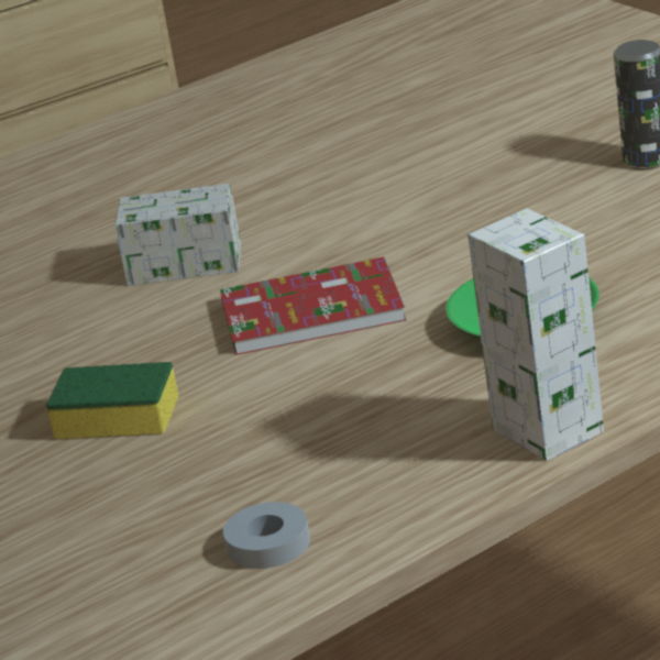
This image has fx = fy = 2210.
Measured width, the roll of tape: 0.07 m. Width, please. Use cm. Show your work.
True size ≈ 7.0 cm, as given
No estimate is needed, so the answer is 7.0 cm.
